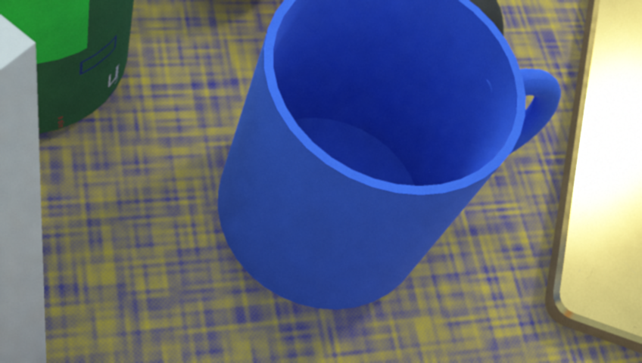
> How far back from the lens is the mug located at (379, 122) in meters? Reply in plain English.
I'd say 0.408 metres.
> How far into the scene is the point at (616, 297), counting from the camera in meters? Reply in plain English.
About 0.399 metres.
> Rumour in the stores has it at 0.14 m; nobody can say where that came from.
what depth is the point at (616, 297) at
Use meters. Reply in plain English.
Roughly 0.399 metres from the viewpoint.
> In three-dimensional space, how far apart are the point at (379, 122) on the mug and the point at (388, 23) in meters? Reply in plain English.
Approximately 0.062 metres.
